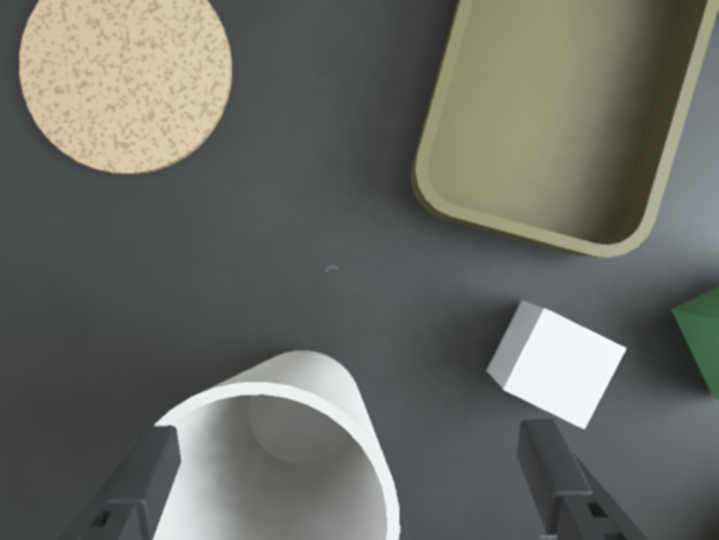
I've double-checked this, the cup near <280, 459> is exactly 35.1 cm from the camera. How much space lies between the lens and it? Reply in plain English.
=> 35.1 cm, as you mentioned.
